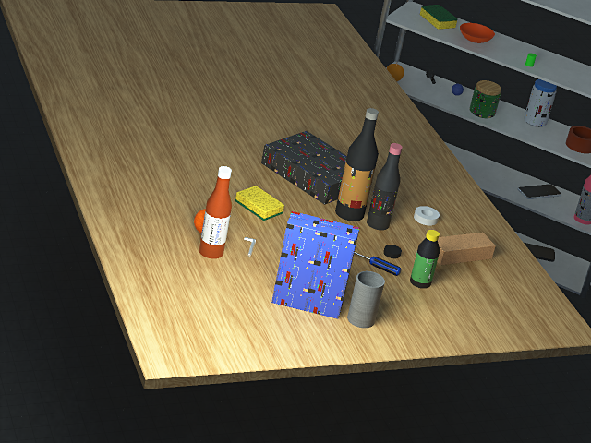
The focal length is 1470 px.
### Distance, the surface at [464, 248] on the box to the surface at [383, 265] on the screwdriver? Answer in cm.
23 cm.

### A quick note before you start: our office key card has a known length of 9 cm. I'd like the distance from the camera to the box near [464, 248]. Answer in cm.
366 cm.

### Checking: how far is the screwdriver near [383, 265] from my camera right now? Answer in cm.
357 cm.

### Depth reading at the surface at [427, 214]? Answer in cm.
384 cm.

